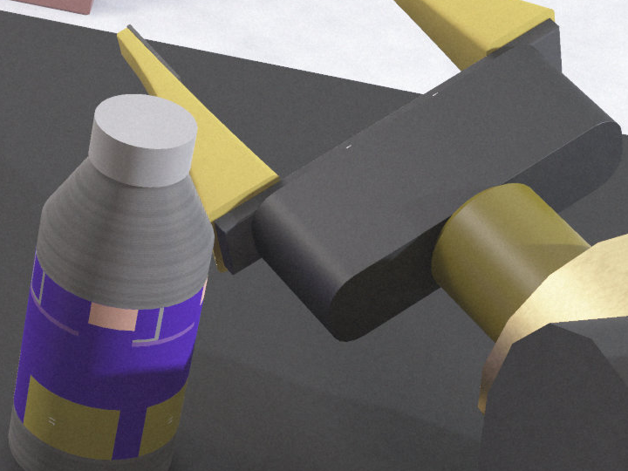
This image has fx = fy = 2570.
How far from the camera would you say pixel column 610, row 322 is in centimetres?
71.7 cm.
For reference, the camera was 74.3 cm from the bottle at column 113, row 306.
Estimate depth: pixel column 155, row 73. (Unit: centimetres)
85.6 cm.
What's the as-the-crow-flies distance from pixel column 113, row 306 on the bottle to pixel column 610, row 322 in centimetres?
14.3 cm.
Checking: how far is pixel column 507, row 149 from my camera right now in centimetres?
80.5 cm.
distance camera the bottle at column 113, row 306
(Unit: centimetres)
74.3 cm.
